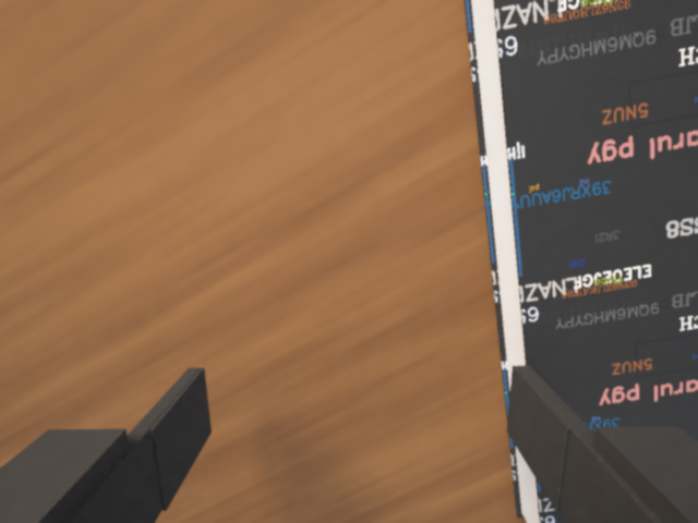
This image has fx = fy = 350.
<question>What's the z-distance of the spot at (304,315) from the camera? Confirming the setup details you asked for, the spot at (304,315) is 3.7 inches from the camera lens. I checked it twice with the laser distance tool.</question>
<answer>3.7 inches</answer>
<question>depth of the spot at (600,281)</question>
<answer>roughly 3 inches</answer>
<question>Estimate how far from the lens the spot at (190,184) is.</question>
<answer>roughly 3.5 inches</answer>
